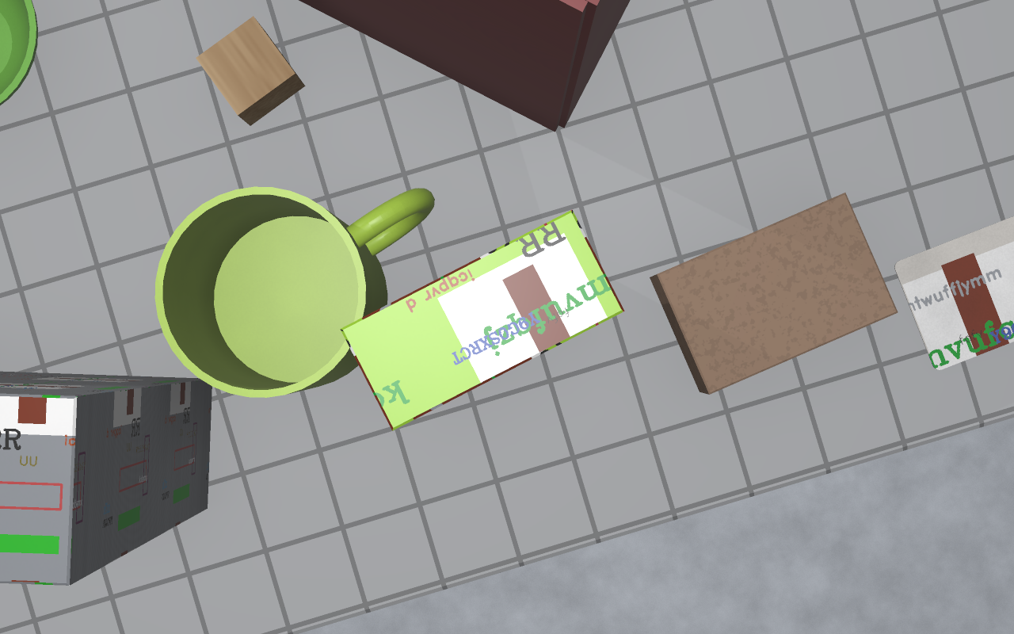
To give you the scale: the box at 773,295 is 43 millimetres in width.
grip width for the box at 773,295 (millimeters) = 43
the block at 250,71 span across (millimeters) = 24
